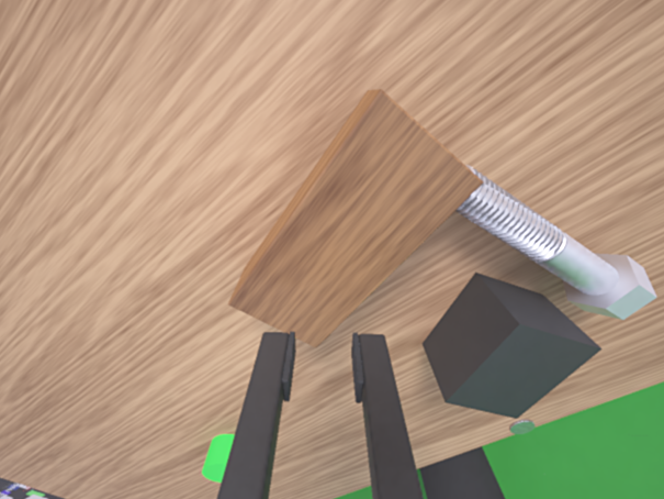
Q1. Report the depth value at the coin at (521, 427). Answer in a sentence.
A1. Measured from the camera, the coin at (521, 427) is 25.7 cm away.

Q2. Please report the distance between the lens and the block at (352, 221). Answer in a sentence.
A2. The block at (352, 221) is at a depth of 11.4 cm.

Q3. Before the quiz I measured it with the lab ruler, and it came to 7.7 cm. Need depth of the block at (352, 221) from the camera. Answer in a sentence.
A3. The distance from the camera to the block at (352, 221) is 7.7 cm.

